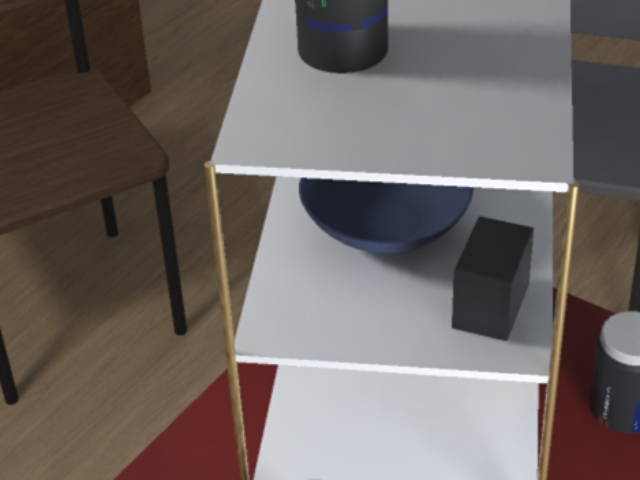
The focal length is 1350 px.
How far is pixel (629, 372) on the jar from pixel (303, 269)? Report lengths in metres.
About 0.495 metres.
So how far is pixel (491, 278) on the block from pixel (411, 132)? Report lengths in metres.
About 0.152 metres.
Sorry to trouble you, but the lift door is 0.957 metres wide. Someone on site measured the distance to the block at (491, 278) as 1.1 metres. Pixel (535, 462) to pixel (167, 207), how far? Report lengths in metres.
About 1.487 metres.
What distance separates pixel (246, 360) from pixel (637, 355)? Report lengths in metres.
About 0.56 metres.
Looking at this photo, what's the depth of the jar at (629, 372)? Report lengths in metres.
About 1.522 metres.
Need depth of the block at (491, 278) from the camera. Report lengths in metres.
1.1 metres.
